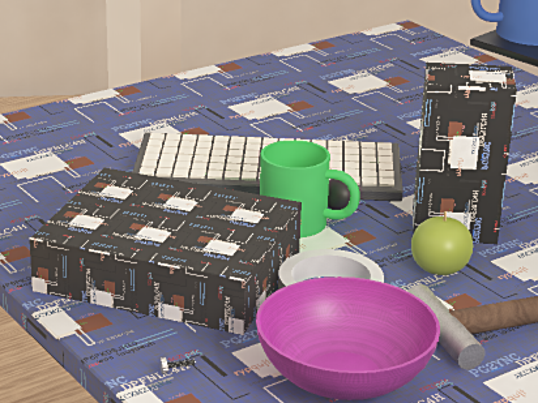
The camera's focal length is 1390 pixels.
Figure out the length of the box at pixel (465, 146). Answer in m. 0.16 m
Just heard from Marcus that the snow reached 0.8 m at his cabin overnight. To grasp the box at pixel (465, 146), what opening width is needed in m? 0.09 m
